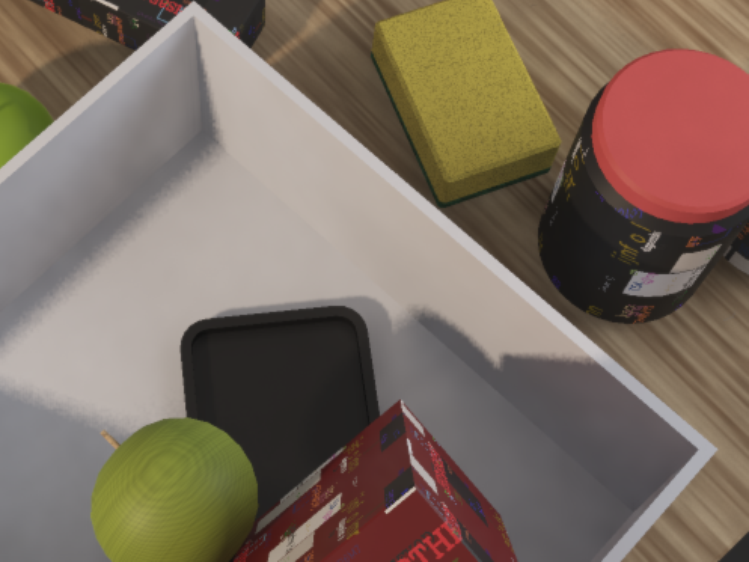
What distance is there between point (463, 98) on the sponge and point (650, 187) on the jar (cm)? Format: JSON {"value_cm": 15.4}
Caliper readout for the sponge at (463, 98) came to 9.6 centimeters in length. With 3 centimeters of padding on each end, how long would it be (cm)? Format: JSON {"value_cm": 15.6}
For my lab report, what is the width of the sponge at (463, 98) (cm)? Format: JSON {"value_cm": 6.5}
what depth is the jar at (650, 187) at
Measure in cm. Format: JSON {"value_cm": 60.3}
